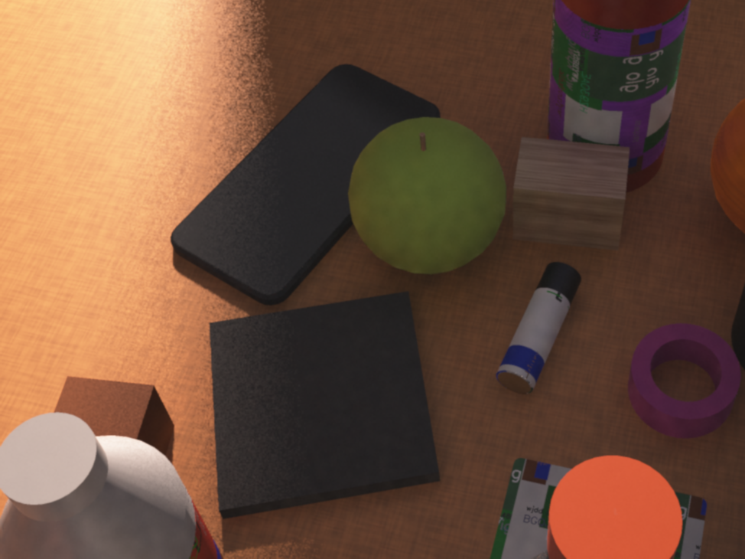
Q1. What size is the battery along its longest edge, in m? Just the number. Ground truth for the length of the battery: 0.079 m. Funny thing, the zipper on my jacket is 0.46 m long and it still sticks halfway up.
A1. 0.079

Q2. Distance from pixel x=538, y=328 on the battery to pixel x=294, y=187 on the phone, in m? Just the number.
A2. 0.182

